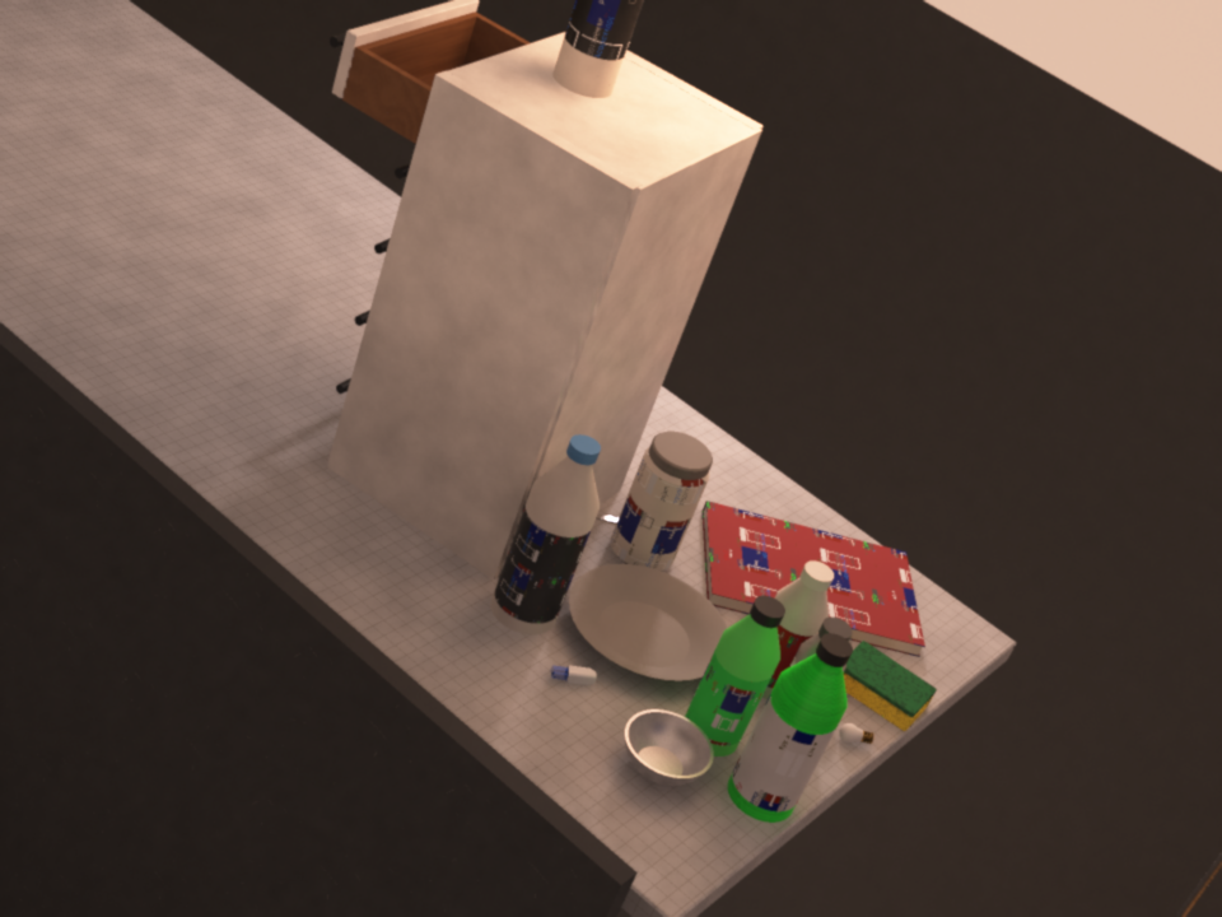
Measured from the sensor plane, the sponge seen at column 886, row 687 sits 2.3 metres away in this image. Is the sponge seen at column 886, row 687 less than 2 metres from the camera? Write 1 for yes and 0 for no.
0
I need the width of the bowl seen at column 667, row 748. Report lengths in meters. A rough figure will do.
0.1 metres
